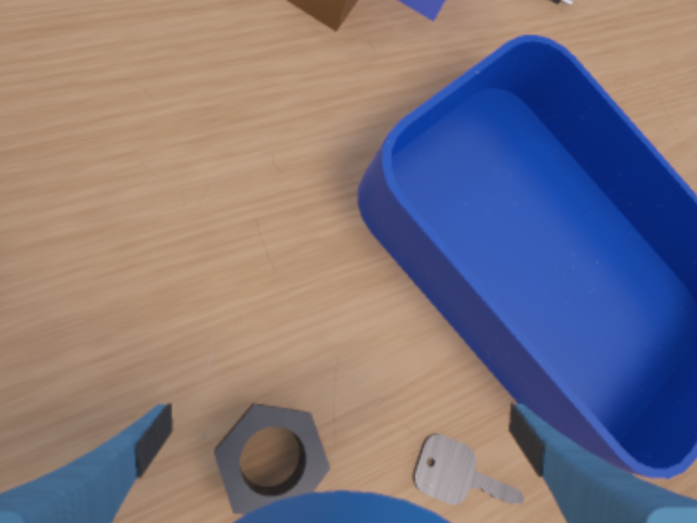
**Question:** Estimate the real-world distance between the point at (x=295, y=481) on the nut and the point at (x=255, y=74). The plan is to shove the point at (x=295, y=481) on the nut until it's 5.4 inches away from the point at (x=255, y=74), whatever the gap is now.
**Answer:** ~7.4 inches

